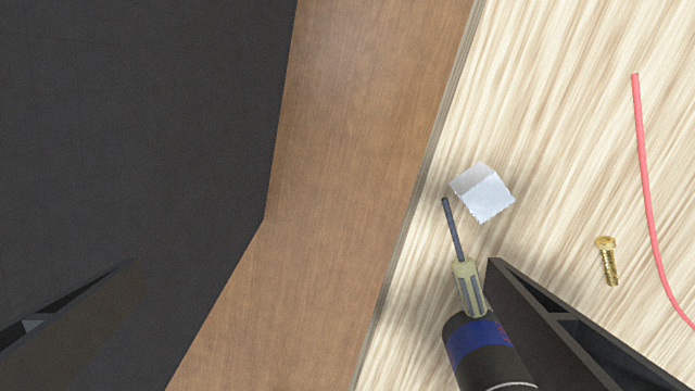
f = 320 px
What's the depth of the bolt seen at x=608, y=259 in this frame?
25.1 cm.
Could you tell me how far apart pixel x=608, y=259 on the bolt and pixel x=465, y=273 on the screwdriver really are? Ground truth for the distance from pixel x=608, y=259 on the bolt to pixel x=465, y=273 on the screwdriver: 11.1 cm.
11.1 cm.
